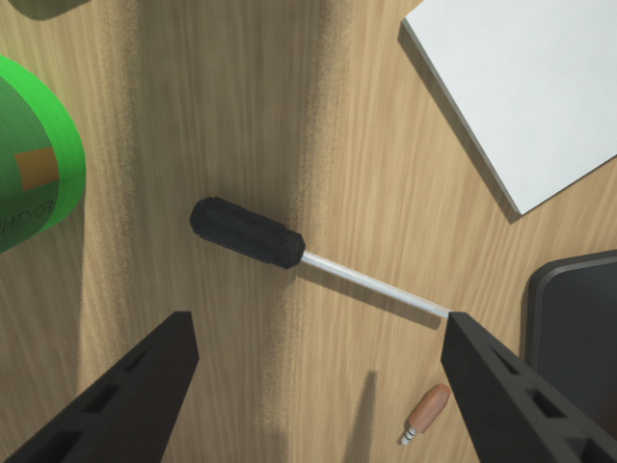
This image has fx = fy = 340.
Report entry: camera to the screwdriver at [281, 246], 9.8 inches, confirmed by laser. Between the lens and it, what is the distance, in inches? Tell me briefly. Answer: 9.8 inches from the camera.
